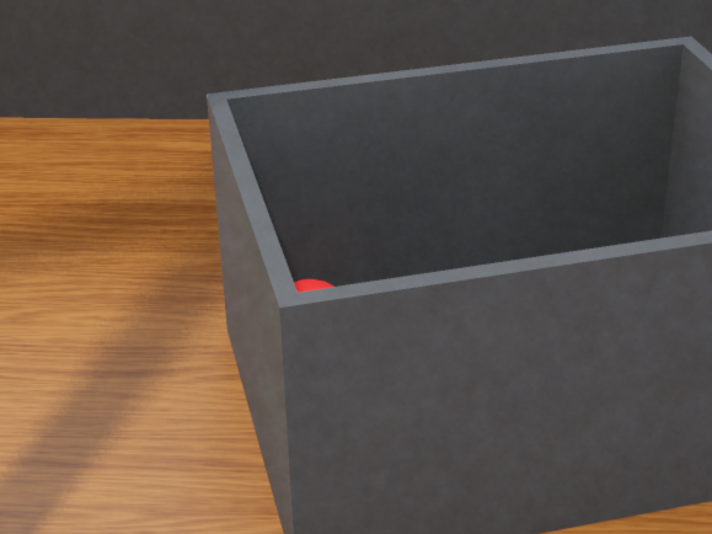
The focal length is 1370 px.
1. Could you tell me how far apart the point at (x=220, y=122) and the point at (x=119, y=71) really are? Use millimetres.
675
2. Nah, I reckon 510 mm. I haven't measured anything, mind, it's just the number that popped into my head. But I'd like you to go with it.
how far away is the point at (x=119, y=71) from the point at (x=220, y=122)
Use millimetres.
675
